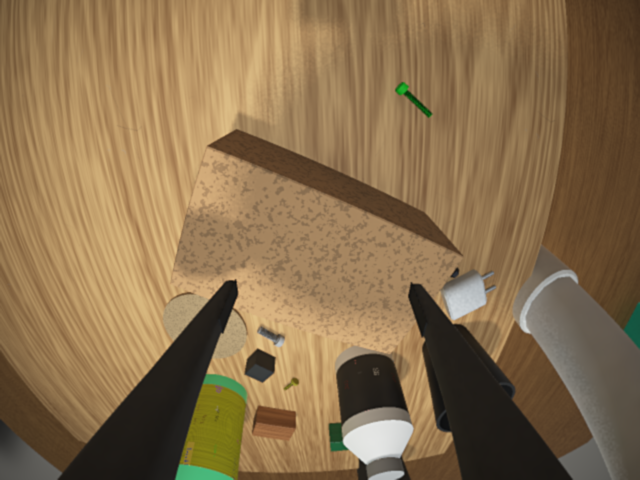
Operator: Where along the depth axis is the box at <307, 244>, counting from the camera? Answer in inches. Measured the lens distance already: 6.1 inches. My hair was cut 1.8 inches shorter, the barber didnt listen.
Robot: 6.1
